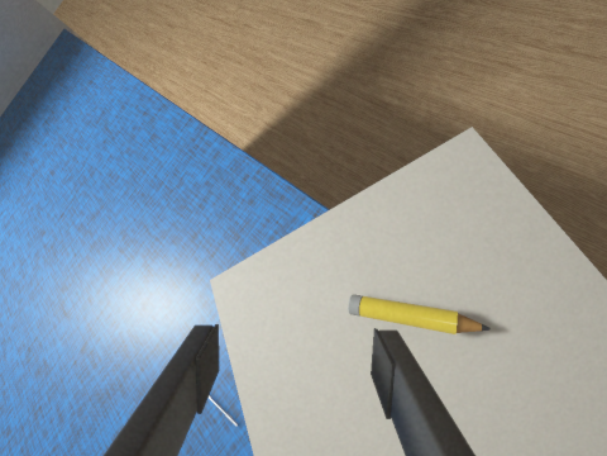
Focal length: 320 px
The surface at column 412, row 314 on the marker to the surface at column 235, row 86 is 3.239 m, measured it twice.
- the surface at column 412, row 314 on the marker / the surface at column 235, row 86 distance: 3.239 m
